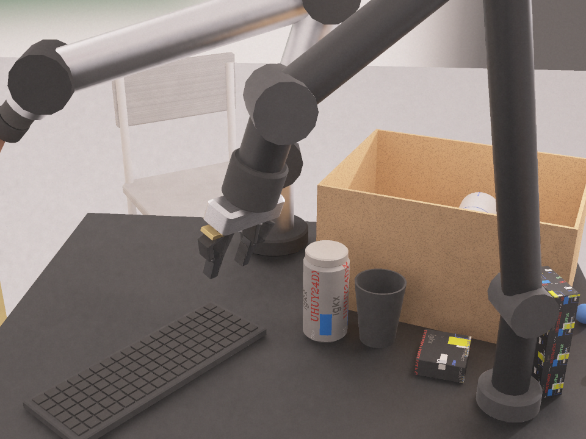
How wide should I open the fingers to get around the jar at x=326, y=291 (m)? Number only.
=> 0.069
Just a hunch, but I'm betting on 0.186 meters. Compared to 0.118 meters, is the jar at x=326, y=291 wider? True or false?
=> False
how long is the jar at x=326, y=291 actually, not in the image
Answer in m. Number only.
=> 0.161
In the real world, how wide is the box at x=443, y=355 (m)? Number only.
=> 0.073
